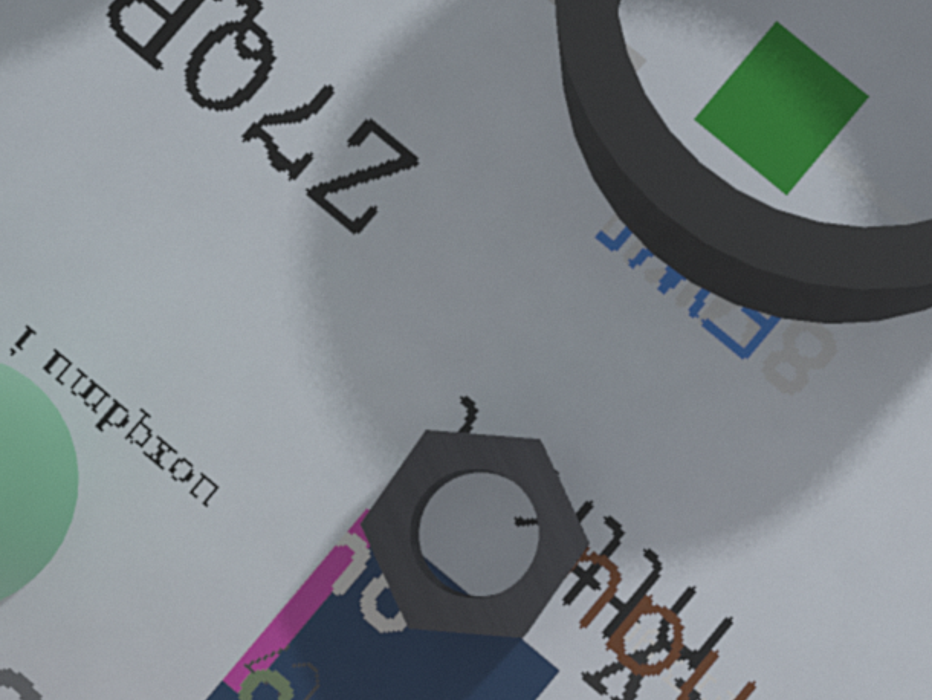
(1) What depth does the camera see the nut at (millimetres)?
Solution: 343 millimeters
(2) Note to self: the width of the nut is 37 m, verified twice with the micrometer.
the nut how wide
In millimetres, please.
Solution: Roughly 37 millimeters. The 37 m figure must have the wrong number or unit.
